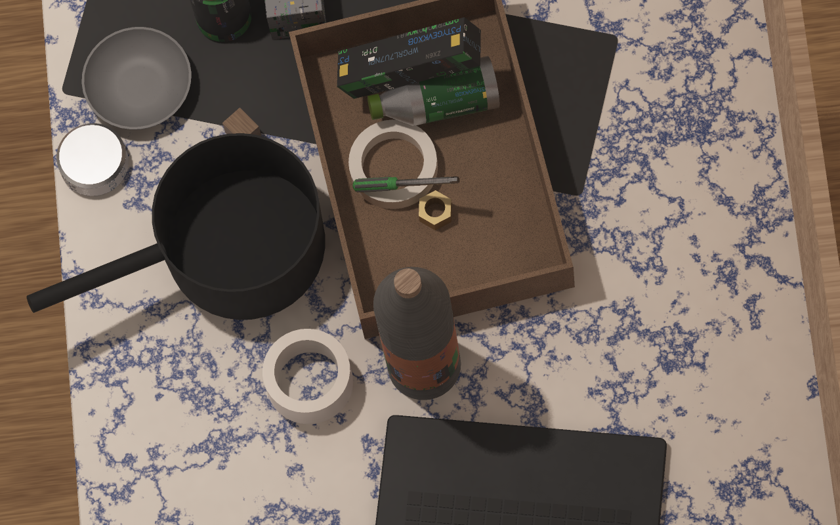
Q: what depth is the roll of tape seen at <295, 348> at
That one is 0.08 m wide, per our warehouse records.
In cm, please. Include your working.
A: Real span ~ 8.0 cm (from the question)
Edges: (265, 387), (349, 365)
Span in the image = sqrt((349 - 265)**2 + (387 - 365)**2) = 87 px
Focal length ~ 3730 px
Distance = focal length * real span / span in the image = 3730 * 8.0 / 87 = 343.0 cm
